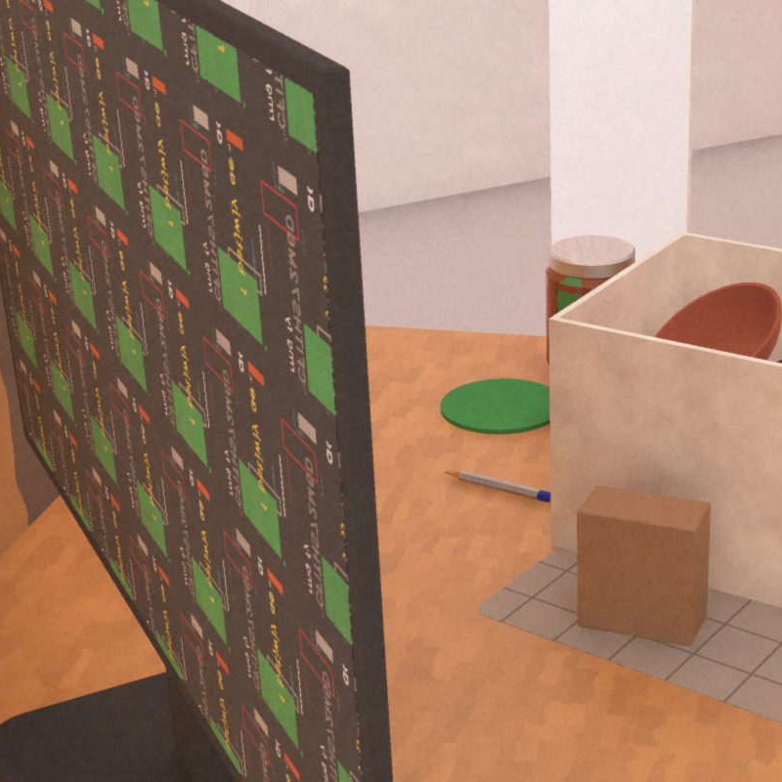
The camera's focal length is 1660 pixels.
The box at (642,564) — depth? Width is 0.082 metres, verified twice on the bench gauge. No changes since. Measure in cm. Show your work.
Physical span = 8.2 cm (as stated)
Edges: (577, 555), (707, 575)
Span in pixels = √((707 - 577)² + (575 - 555)²) = 132 px
Distance = focal length × physical span / span in pixels = 1660 × 8.2 / 132 = 103.1 cm
